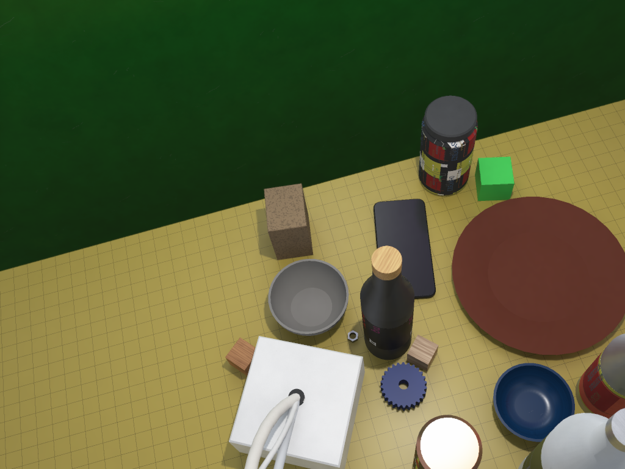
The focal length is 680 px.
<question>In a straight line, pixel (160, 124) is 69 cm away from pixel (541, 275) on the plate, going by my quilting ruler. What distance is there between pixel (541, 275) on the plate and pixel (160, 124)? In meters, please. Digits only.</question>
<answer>0.69</answer>
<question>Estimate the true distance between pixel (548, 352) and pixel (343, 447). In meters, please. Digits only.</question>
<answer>0.279</answer>
